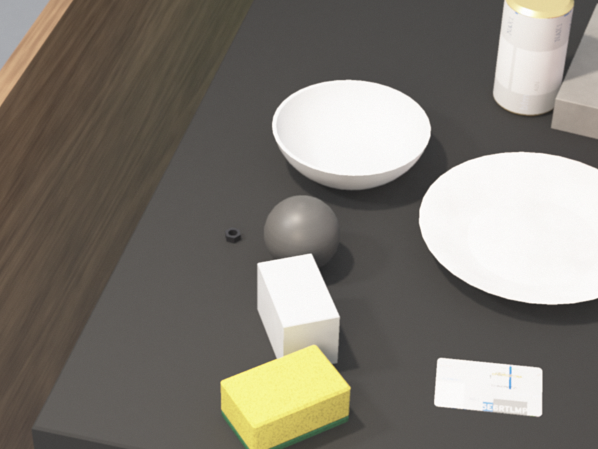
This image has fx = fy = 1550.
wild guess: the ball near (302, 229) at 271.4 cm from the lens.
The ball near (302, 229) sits 132.2 cm from the camera.
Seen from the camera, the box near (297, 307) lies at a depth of 125.4 cm.
